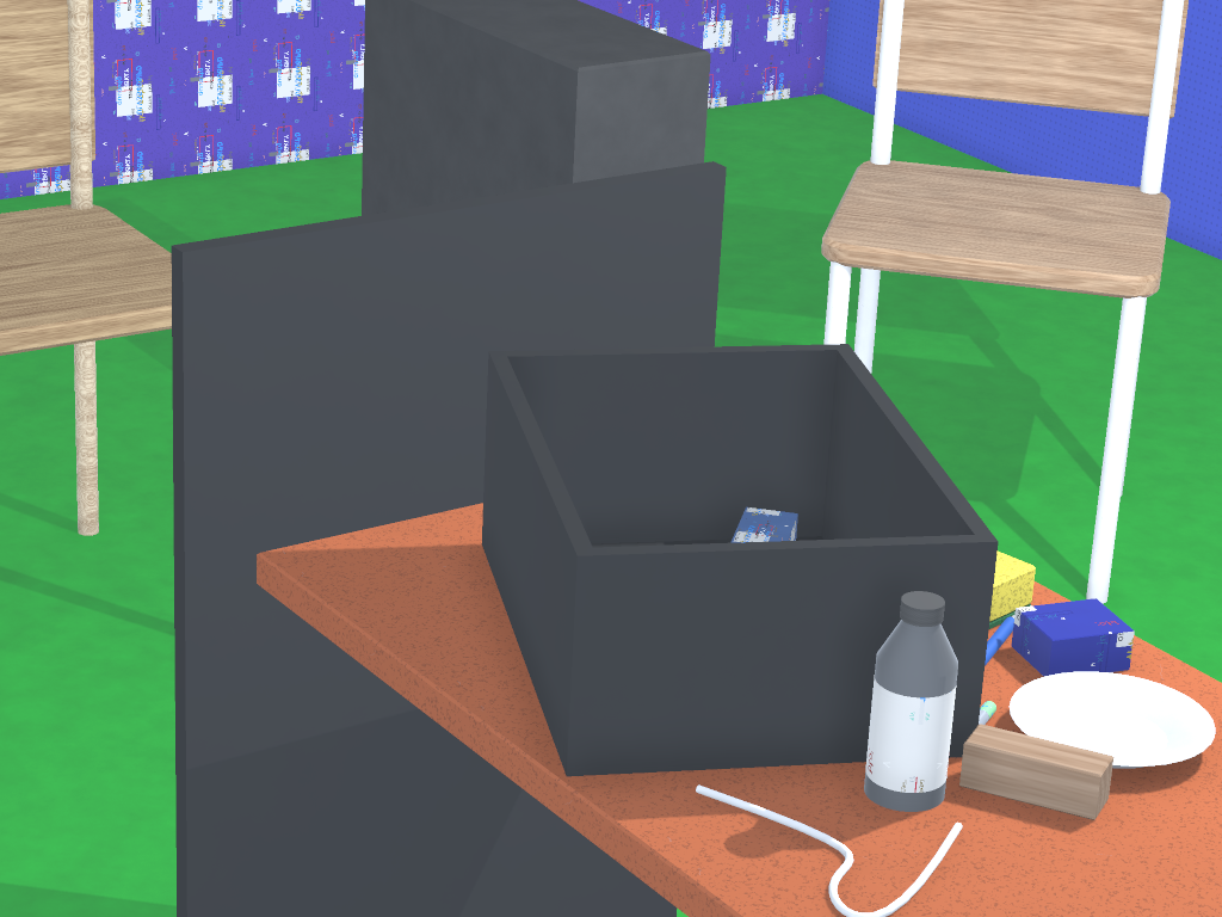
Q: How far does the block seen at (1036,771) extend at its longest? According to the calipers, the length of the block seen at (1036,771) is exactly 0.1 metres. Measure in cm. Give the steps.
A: True size ≈ 10.0 cm (given)
So the length is 10.0 cm.
